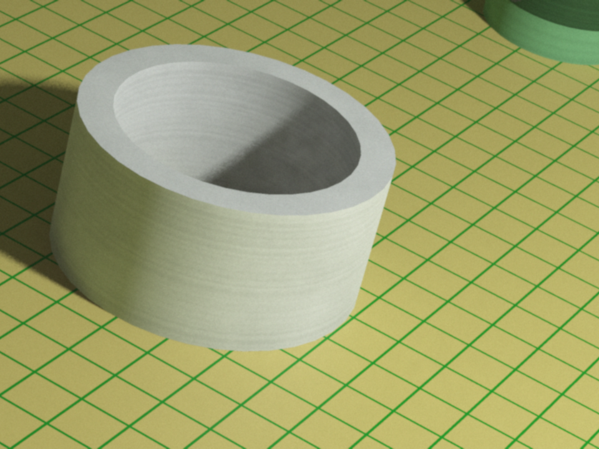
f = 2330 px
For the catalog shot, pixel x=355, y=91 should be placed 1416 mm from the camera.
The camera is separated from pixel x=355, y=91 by 841 mm.
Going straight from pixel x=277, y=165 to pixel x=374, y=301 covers 56 mm.
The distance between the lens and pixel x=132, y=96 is 718 mm.
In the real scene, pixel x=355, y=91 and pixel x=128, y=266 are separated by 189 mm, point to point.
